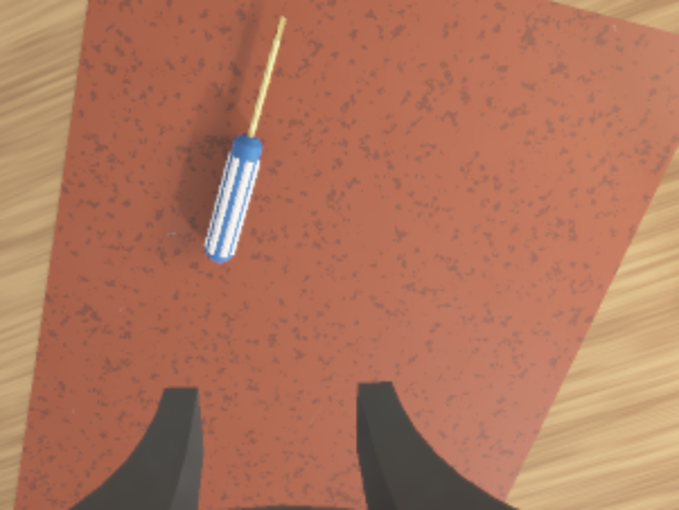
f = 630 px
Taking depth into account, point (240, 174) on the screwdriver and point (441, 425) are 0.189m apart.
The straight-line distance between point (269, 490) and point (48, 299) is 0.172m.
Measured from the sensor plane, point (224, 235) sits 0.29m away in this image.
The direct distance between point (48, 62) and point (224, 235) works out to 0.111m.
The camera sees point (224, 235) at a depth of 0.29m.
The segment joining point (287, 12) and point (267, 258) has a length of 0.118m.
